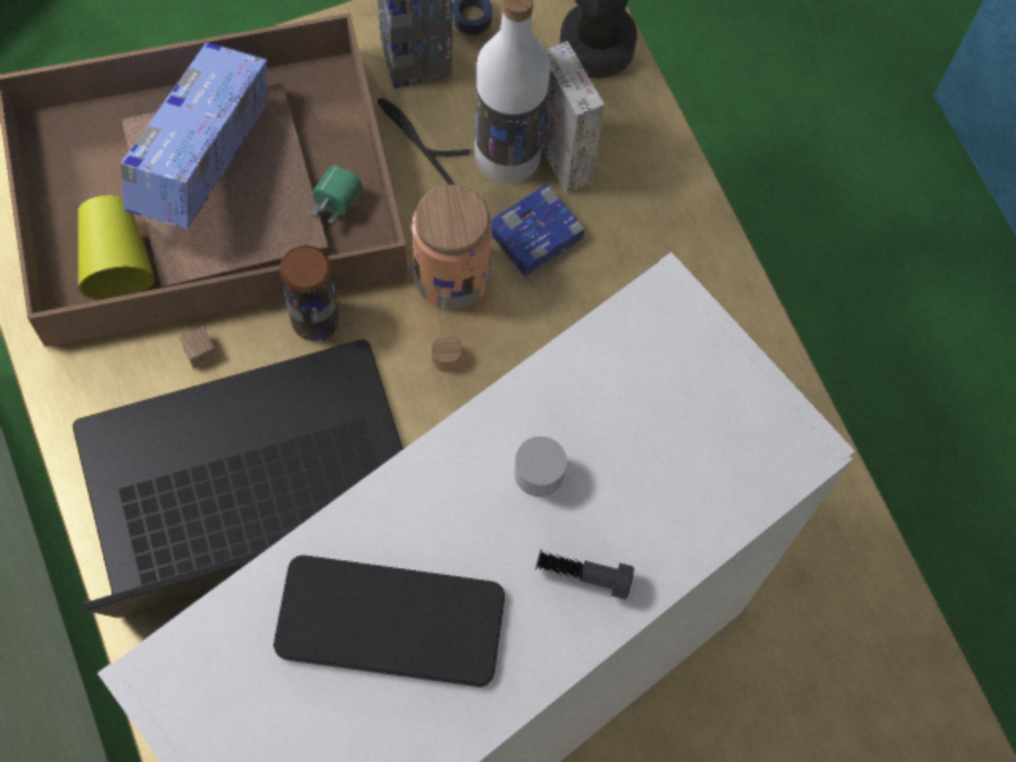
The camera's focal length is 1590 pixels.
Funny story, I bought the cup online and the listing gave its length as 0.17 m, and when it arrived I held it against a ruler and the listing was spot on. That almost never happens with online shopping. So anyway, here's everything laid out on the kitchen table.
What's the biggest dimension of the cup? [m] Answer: 0.17 m
